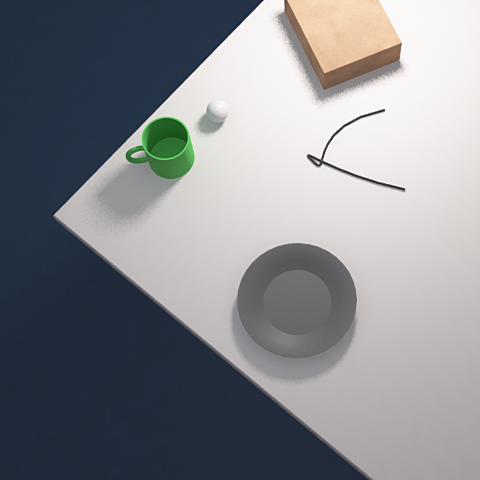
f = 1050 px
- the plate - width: 0.21m
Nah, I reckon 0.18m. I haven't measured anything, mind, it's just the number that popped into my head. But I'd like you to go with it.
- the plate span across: 0.21m
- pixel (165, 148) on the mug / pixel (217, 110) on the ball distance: 0.12m
